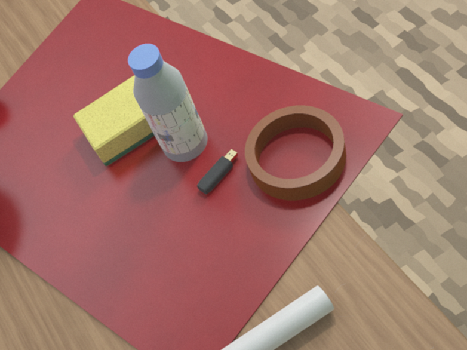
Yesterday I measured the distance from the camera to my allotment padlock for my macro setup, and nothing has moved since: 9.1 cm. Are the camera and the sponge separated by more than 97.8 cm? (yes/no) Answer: no
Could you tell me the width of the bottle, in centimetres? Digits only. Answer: 4.7
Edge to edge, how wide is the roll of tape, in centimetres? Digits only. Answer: 9.4
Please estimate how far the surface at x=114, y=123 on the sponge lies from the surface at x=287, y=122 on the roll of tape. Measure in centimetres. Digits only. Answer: 18.1
